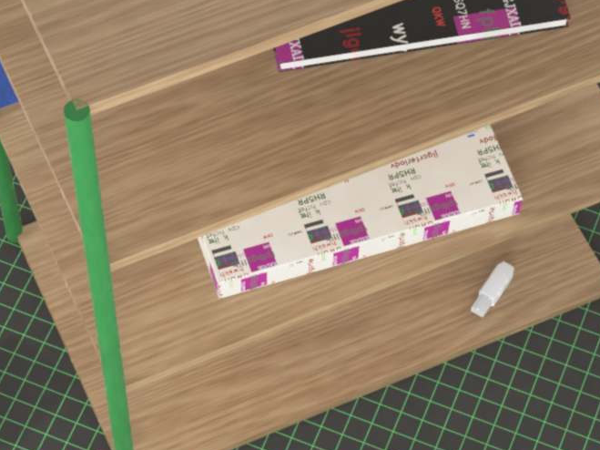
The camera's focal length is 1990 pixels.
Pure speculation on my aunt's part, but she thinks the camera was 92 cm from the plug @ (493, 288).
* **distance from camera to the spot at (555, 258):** 167.1 cm
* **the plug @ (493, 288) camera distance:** 163.9 cm
